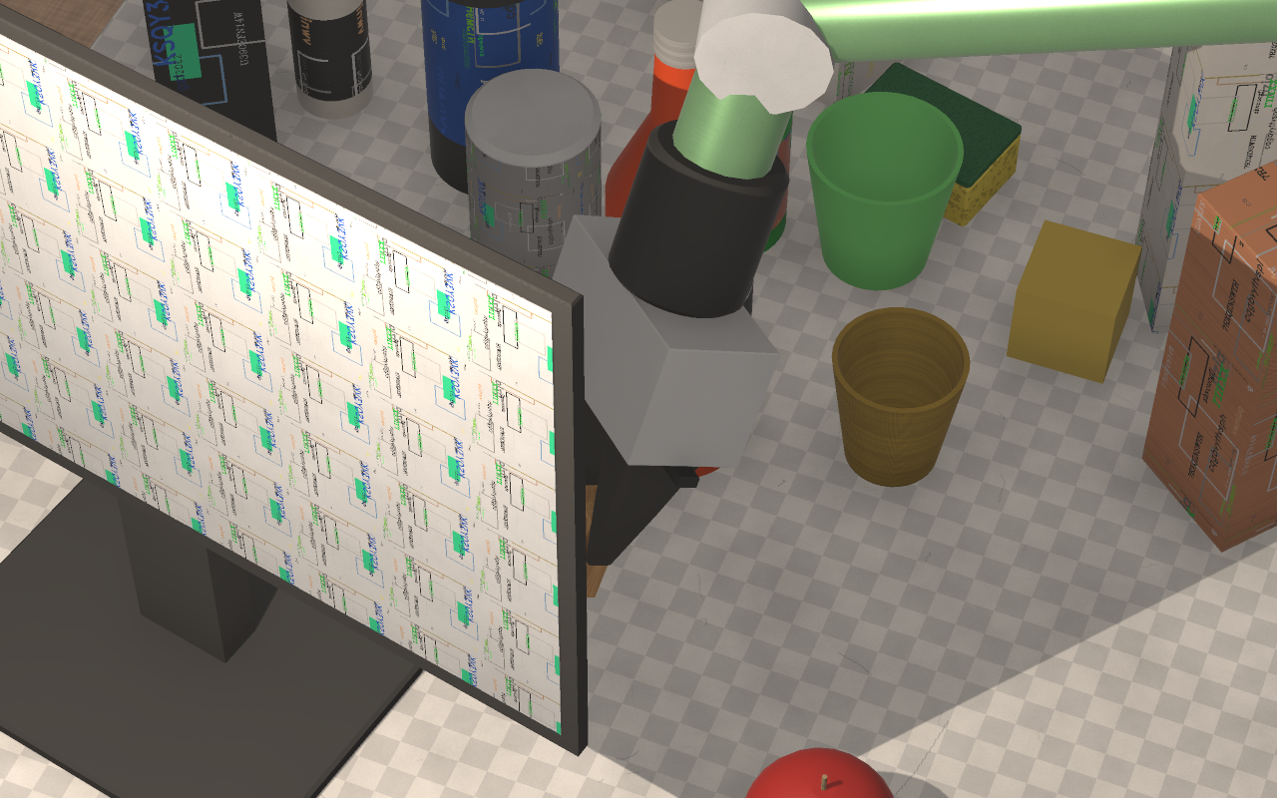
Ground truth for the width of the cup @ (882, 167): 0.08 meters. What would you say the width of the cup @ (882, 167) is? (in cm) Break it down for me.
Actual span = 8.0 cm (your figure)
So the width is 8.0 cm.
